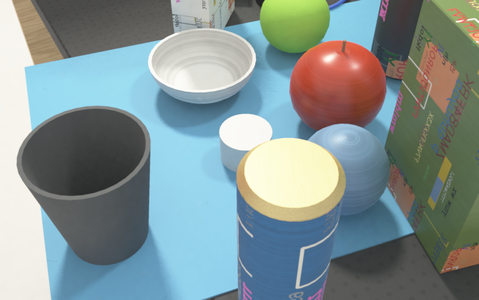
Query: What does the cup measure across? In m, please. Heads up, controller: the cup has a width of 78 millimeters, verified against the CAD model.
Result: 0.078
